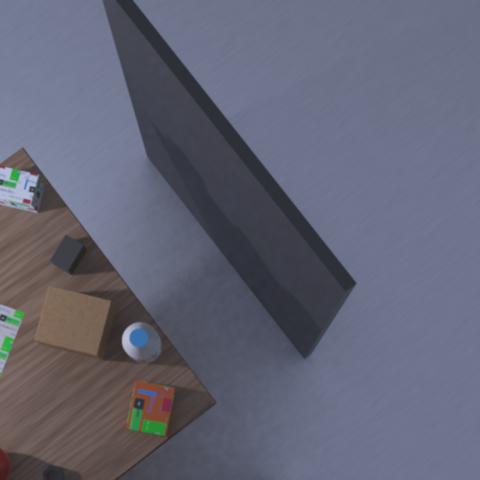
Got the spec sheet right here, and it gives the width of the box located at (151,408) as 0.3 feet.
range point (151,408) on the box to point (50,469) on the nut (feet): 0.9
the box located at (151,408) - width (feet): 0.3
